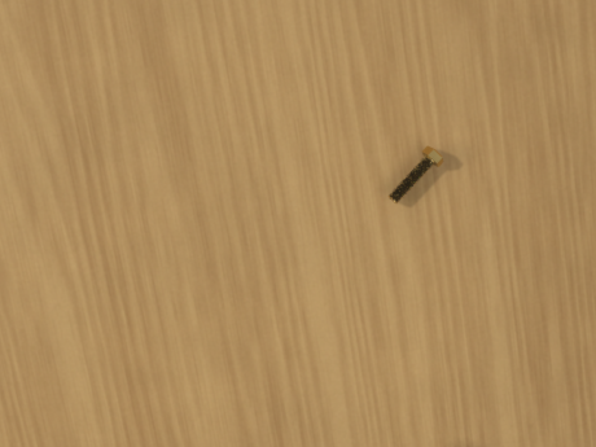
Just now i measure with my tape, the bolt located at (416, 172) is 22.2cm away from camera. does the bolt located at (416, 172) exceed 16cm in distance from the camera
Yes
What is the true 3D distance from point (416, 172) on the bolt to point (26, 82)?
15.1cm
